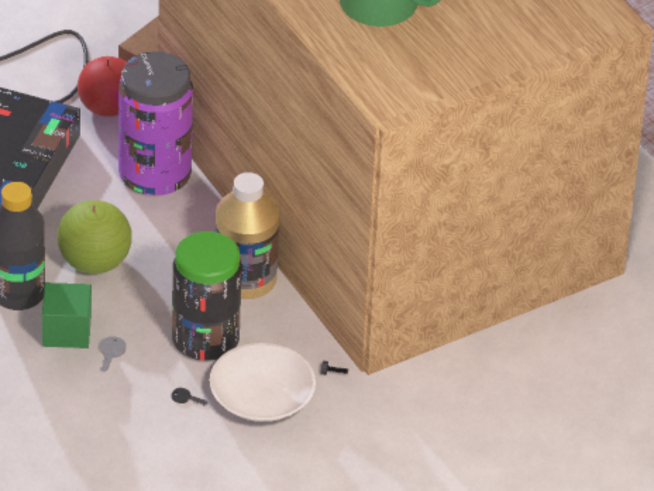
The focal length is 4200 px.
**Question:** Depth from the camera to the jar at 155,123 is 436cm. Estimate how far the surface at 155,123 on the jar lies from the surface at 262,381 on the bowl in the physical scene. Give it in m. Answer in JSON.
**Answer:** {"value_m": 0.31}

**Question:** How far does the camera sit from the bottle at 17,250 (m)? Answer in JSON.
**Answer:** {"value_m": 4.26}

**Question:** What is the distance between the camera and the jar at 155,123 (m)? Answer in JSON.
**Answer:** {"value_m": 4.36}

